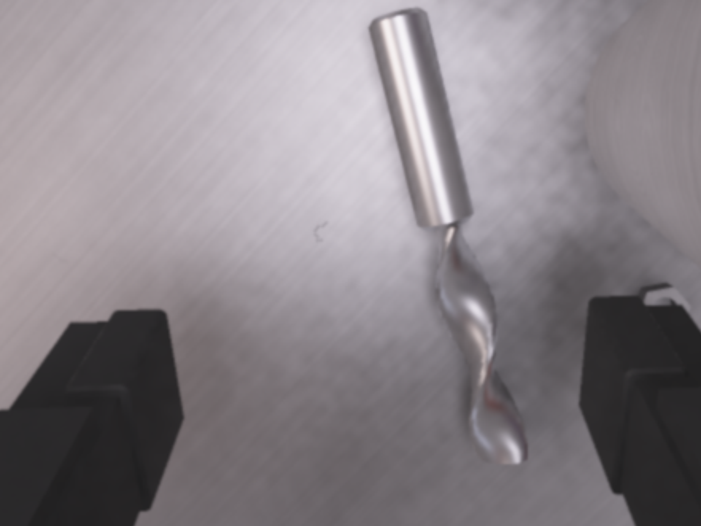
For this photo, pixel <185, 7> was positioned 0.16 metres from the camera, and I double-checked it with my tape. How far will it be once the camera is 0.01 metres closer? 0.15 metres
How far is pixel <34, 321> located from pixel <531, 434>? around 0.11 metres
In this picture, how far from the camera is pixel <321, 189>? around 0.165 metres
